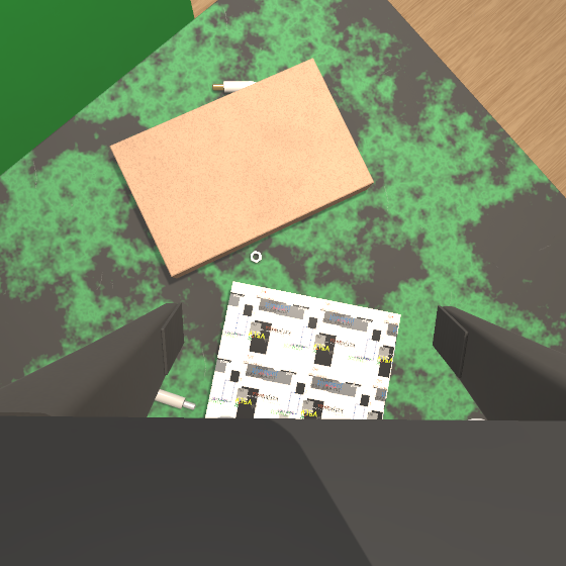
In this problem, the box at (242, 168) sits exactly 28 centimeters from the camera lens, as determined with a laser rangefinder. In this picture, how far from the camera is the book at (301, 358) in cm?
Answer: 28 centimeters
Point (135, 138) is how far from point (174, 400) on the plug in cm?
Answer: 18 centimeters
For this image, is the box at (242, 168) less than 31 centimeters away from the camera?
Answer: yes
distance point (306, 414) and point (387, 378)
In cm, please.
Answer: 6 centimeters
